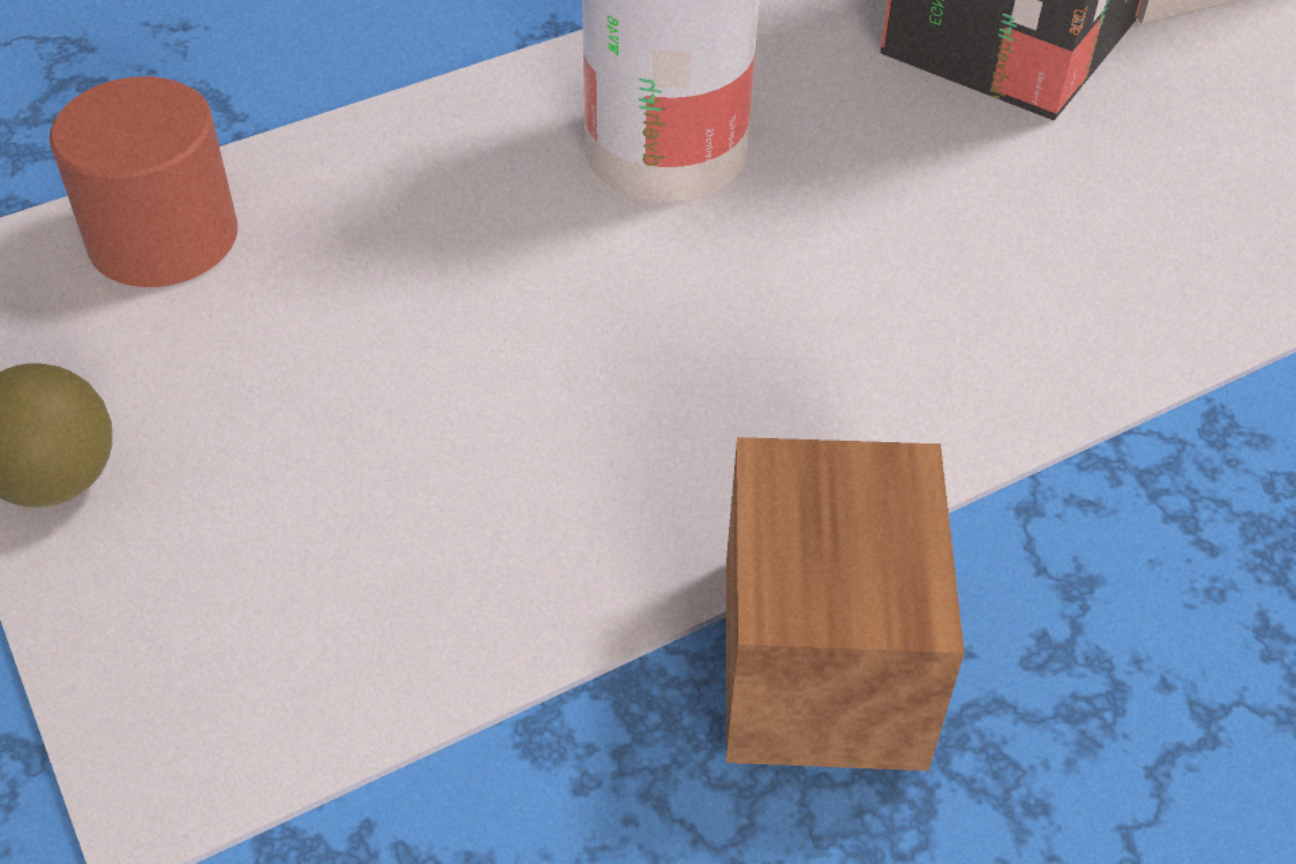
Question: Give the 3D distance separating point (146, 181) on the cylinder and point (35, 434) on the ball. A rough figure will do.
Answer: 0.09 meters

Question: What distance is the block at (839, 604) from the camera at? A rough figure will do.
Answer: 0.36 meters

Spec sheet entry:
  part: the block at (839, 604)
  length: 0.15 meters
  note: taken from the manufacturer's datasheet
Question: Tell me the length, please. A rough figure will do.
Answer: 0.15 meters

